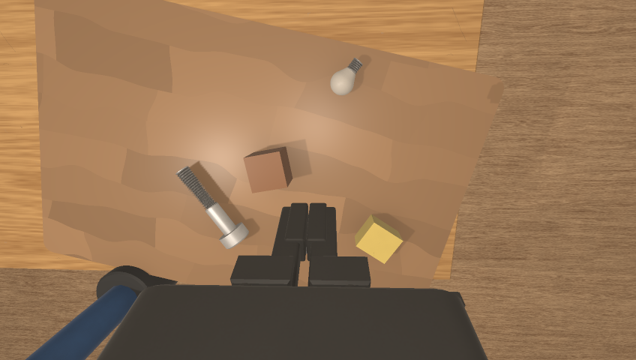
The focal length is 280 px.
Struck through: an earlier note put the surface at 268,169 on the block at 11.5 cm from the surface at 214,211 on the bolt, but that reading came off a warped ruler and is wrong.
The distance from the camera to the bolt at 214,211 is 37.6 cm.
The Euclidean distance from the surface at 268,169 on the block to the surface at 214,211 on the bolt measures 10.3 cm.
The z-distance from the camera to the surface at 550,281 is 107.9 cm.
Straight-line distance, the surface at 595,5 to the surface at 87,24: 128 cm.
